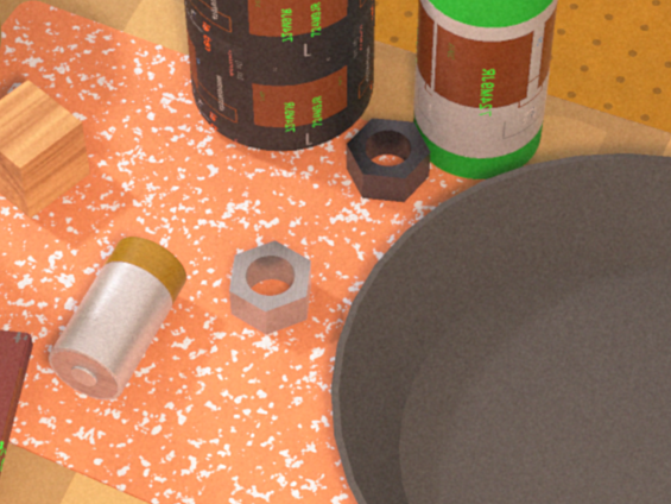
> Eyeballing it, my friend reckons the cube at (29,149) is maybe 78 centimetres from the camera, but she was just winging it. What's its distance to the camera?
Around 88 centimetres
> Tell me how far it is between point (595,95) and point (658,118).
Around 7 centimetres
